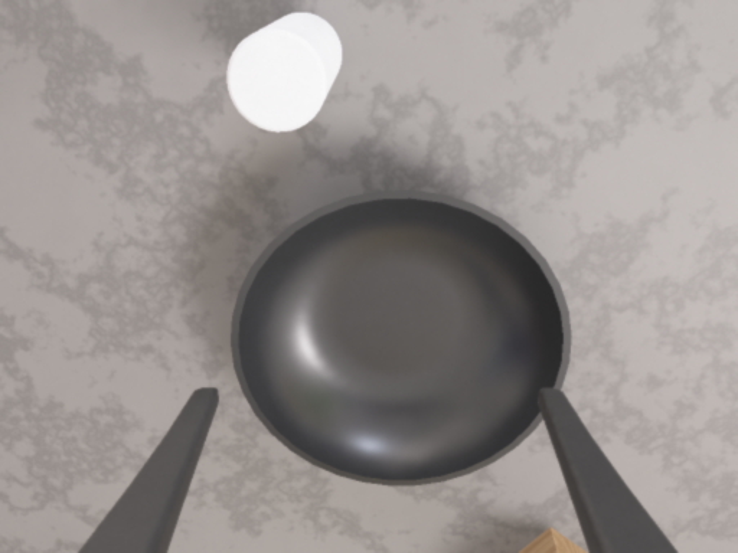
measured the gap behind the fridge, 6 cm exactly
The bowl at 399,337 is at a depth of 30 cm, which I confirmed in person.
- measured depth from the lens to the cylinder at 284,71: 19.7 cm
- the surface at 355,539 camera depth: 35.3 cm
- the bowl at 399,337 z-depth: 30 cm
